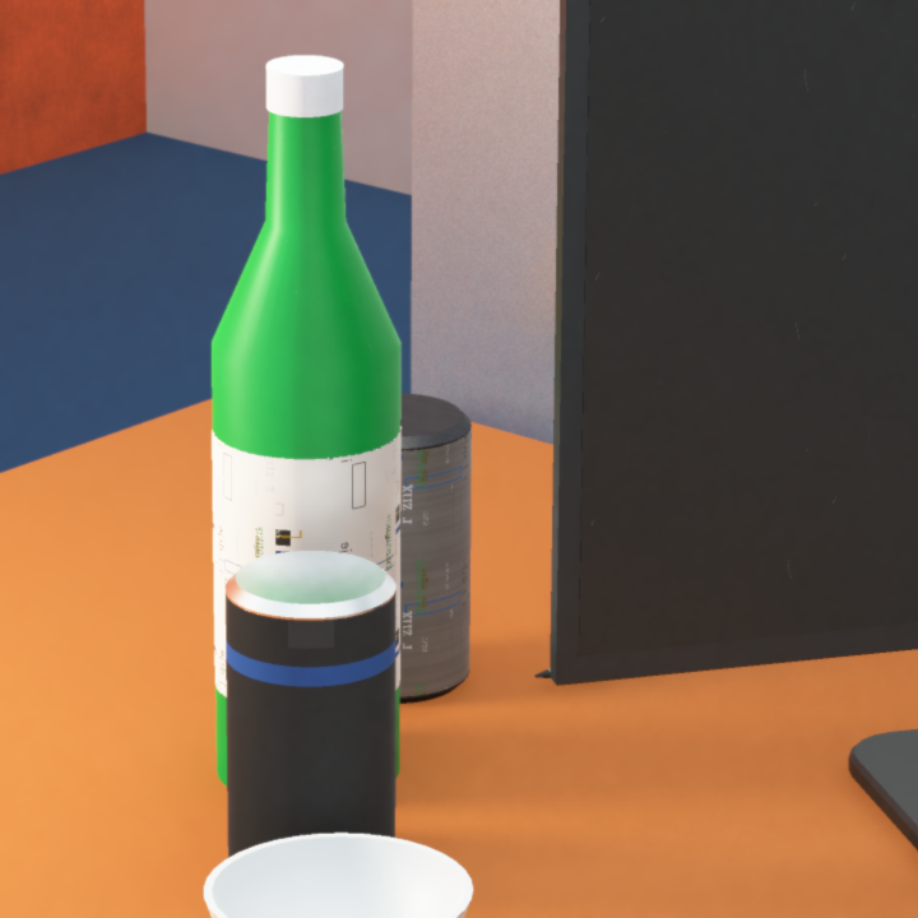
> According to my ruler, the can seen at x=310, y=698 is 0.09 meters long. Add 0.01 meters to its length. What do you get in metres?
0.1
